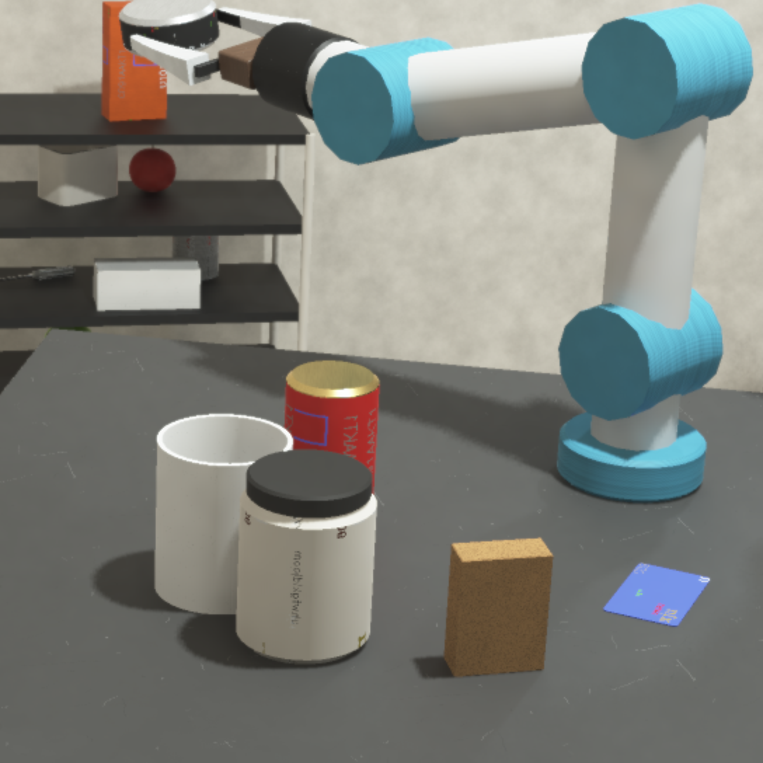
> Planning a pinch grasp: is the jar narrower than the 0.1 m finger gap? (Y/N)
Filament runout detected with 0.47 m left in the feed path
Y
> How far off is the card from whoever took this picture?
1.62 m from the camera.
